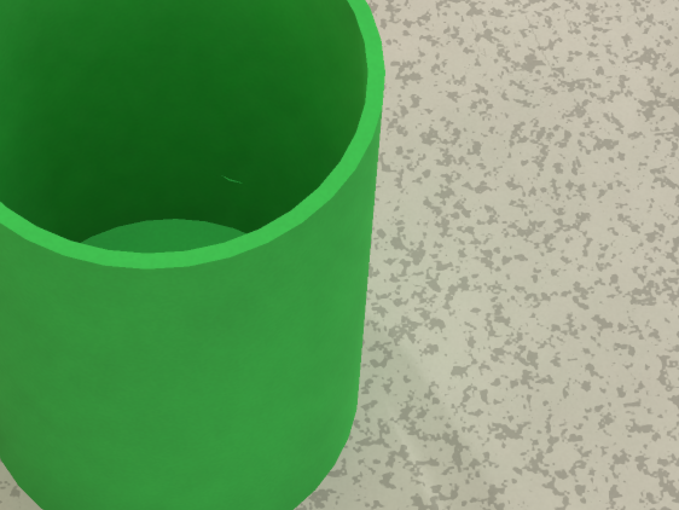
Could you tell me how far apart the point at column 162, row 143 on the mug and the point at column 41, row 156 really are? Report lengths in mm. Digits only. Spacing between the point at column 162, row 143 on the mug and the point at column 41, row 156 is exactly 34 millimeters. 34
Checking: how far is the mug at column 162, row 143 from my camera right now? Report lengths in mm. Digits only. 613
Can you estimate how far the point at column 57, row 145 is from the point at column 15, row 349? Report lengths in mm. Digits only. 77
